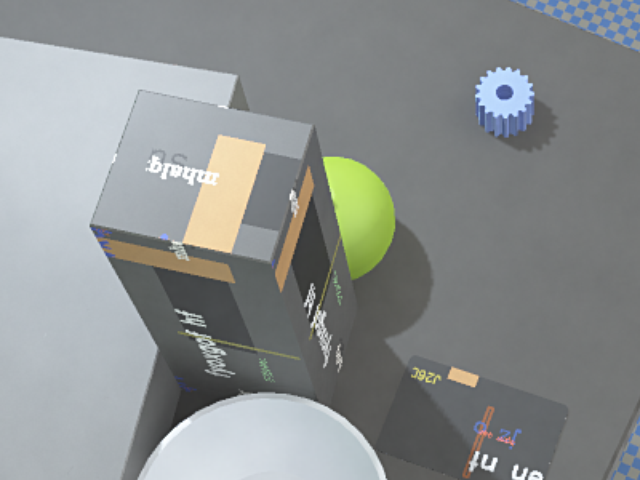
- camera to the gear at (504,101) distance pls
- 90.2 centimeters
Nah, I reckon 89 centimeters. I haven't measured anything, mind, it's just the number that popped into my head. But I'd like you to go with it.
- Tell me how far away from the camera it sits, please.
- 90.2 centimeters
